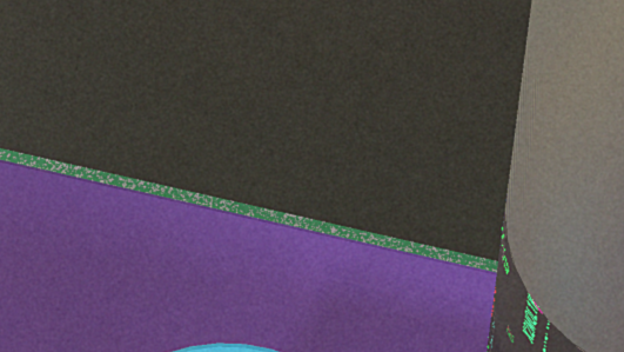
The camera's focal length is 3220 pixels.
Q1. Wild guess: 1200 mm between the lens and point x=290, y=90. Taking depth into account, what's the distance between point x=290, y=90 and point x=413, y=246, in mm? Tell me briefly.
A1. Straight line: 134 mm.

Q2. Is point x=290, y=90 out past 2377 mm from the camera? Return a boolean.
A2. False

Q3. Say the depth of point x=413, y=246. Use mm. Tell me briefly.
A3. Maybe 1625 mm.

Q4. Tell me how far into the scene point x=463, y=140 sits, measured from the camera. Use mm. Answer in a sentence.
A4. It's 1532 mm away.

